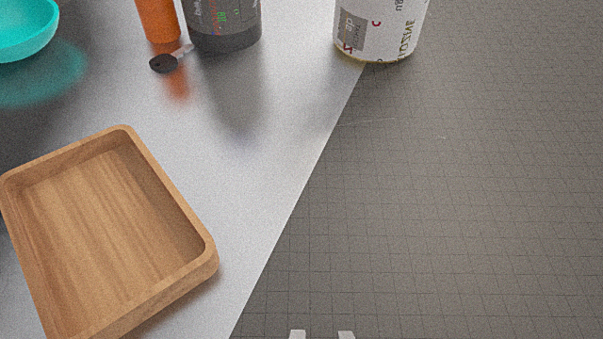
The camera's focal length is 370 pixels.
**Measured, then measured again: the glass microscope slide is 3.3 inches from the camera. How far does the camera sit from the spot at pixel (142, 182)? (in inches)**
7.9 inches

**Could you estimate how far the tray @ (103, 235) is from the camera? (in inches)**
7.1 inches

